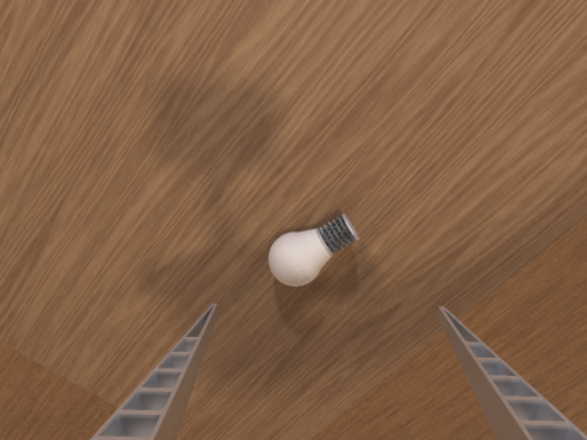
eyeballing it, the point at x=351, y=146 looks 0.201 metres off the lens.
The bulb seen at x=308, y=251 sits 0.265 metres from the camera.
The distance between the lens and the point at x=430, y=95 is 0.258 metres.
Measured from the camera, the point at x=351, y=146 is 0.273 metres away.
